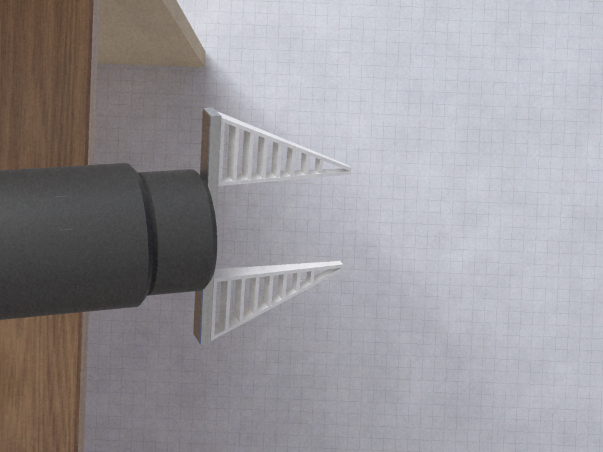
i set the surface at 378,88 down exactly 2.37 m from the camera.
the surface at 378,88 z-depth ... 2.37 m.
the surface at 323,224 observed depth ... 2.37 m.
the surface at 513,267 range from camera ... 2.38 m.
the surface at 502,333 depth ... 2.38 m.
